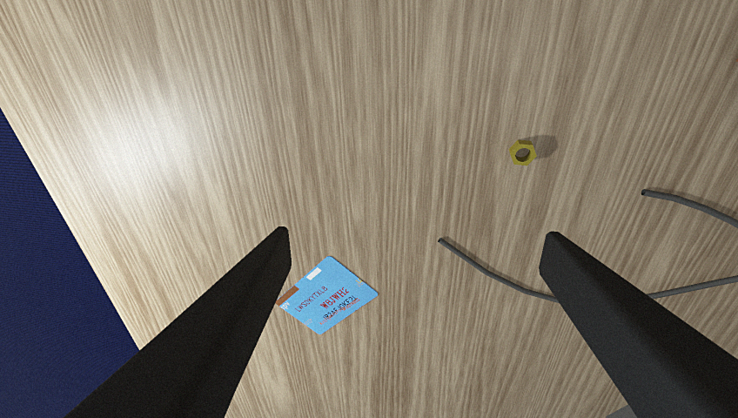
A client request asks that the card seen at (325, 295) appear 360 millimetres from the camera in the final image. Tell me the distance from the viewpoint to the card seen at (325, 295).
About 314 millimetres.

